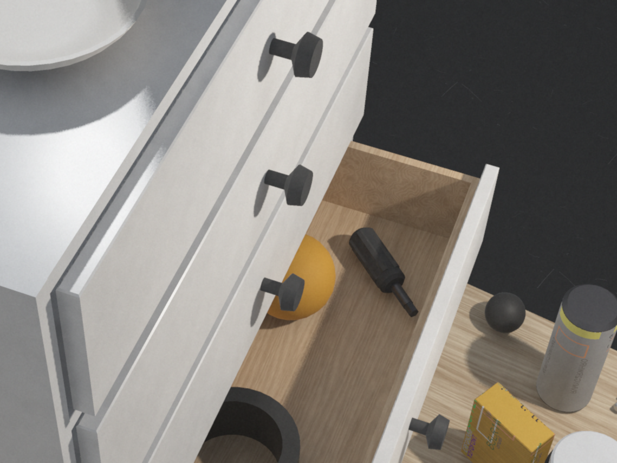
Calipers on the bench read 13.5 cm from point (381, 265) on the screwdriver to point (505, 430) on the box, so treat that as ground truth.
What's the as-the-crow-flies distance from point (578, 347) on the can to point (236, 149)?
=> 38.1 cm
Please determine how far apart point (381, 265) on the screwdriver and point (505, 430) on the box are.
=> 13.5 cm
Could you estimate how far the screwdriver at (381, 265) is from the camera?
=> 87.8 cm
